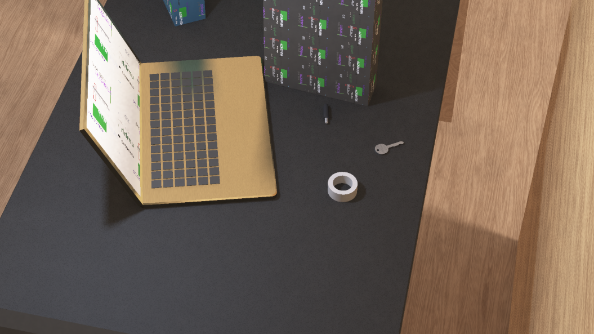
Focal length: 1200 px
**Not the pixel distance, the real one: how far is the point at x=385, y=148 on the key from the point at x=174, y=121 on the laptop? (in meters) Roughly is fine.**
0.4 m

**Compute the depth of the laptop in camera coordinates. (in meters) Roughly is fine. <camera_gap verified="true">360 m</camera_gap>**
Roughly 2 m. The 360 m figure must have the wrong number or unit.

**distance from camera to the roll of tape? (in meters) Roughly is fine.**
2 m

